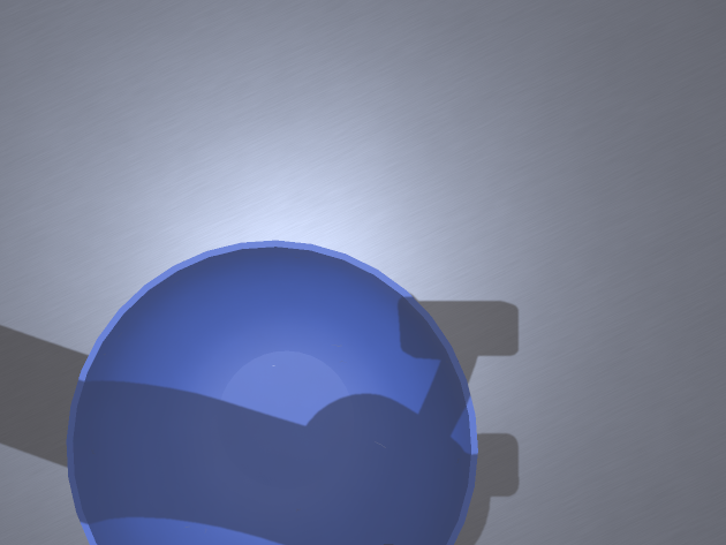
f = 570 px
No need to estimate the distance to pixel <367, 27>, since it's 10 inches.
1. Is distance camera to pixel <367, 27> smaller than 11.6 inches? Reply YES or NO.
YES
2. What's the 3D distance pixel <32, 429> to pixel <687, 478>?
11.1 inches
